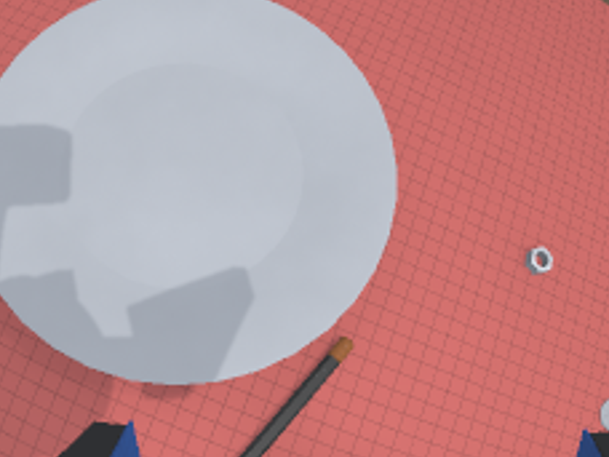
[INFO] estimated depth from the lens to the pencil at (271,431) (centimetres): 31.3
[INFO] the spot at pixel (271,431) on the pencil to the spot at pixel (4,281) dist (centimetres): 16.5
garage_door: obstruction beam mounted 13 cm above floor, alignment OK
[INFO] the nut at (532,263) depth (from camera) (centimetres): 37.7
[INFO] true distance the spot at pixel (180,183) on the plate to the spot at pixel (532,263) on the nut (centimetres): 22.9
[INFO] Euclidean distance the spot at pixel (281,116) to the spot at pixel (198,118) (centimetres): 5.2
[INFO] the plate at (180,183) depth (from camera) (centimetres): 35.4
